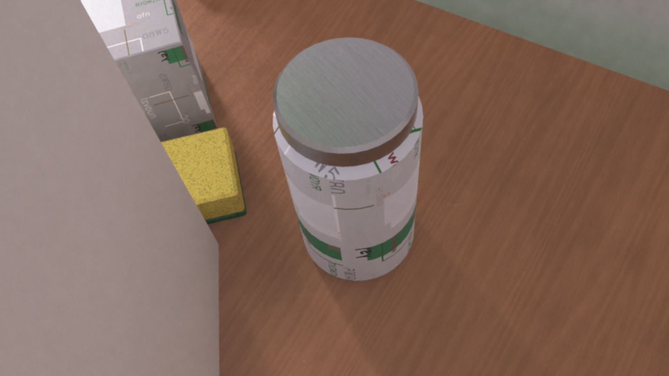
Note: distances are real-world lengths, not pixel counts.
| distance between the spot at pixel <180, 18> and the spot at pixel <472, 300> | 274 mm |
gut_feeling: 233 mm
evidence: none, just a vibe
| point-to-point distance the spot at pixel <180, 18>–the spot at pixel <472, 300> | 274 mm |
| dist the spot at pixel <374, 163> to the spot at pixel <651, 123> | 260 mm |
